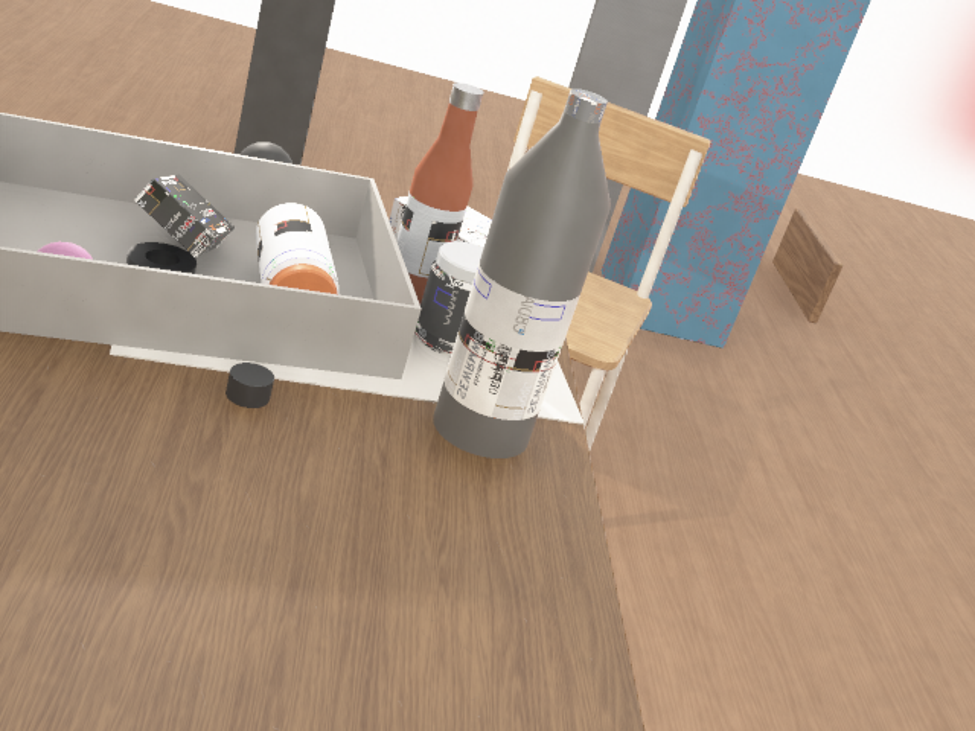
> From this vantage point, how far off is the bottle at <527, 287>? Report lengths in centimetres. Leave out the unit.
92.3
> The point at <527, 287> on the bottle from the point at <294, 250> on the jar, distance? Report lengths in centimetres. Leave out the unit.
26.7
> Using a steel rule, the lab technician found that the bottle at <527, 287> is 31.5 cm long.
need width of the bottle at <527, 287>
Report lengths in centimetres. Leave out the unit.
8.5
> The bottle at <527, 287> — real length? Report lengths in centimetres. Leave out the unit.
31.5
